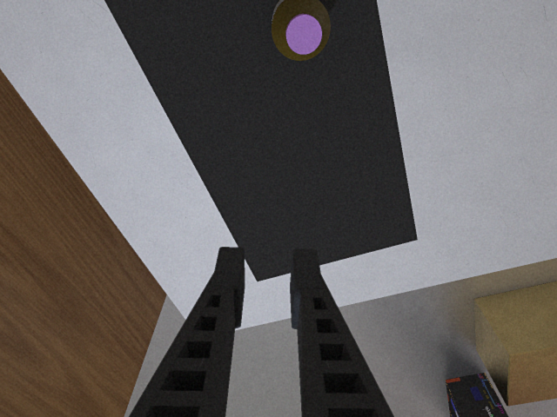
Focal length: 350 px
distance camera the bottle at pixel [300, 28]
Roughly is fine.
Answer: 29 centimetres
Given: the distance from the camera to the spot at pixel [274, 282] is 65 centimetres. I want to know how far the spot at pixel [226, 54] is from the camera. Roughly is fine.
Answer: 43 centimetres
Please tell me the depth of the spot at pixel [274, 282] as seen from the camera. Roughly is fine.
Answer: 65 centimetres
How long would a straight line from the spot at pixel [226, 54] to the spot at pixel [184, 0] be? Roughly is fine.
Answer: 7 centimetres
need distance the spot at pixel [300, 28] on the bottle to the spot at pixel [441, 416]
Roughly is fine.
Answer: 253 centimetres
